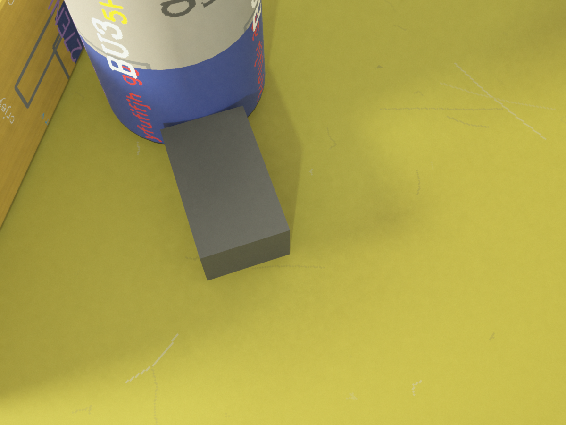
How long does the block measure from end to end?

approx. 5.7 cm

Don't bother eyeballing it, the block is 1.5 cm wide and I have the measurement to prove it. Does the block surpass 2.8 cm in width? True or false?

false

